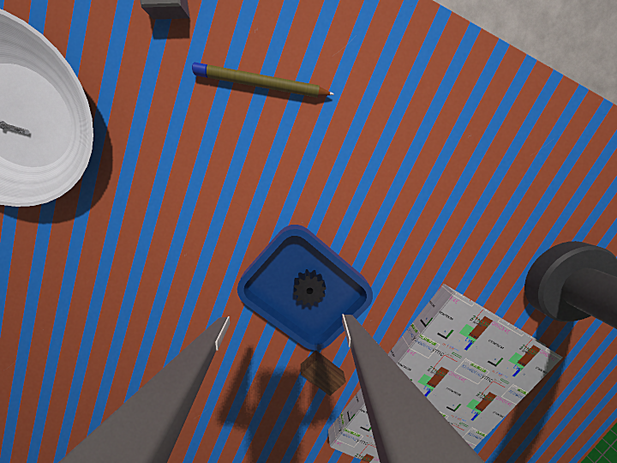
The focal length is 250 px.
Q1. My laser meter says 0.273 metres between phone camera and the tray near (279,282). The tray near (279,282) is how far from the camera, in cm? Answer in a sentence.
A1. The tray near (279,282) is at a depth of 27.3 centimeters.

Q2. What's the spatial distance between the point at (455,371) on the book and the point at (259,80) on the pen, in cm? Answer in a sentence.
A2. From the point at (455,371) on the book to the point at (259,80) on the pen it is 36.7 centimeters.

